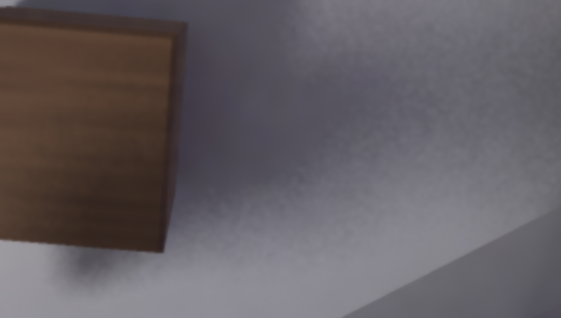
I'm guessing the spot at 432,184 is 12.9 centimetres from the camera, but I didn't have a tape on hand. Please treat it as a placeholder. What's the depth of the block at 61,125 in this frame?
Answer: Approx. 8.6 centimetres
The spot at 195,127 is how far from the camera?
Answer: Approx. 12.2 centimetres
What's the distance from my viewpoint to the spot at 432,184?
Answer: Approx. 13.1 centimetres
